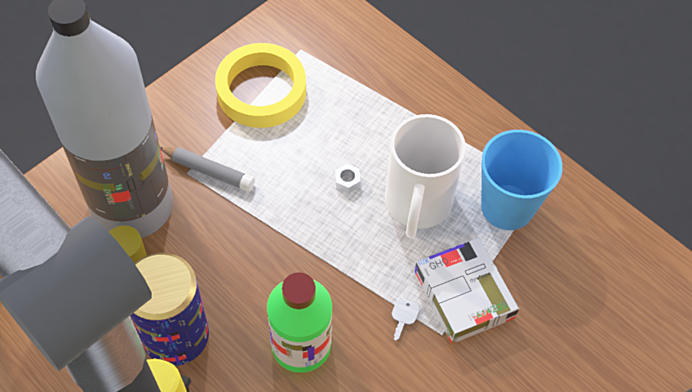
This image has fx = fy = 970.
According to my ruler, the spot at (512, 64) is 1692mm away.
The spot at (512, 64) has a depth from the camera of 1692mm.
